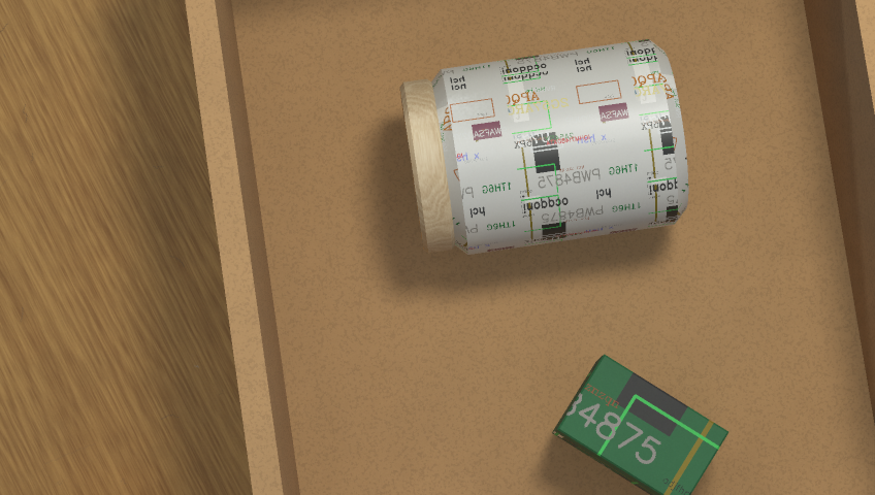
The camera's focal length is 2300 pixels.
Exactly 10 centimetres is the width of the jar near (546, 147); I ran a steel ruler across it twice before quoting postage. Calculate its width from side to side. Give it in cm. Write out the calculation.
Real size ~ 10.0 cm, as given
Answer: 10.0 cm
